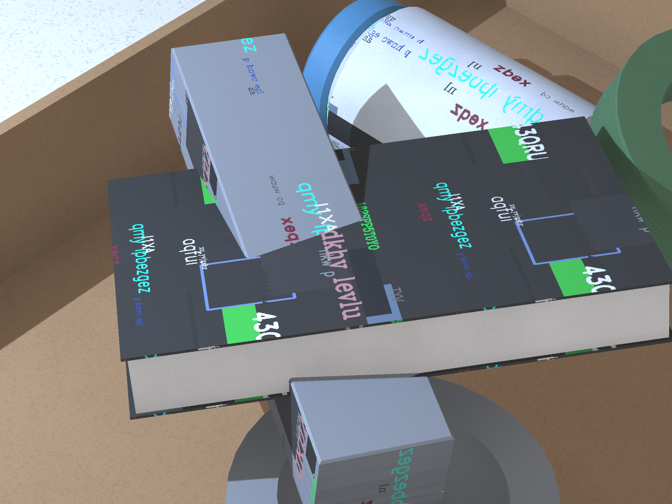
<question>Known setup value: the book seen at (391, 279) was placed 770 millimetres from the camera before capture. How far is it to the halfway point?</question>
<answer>385 millimetres</answer>
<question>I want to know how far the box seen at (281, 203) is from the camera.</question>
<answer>roughly 815 millimetres</answer>
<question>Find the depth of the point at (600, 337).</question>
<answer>roughly 763 millimetres</answer>
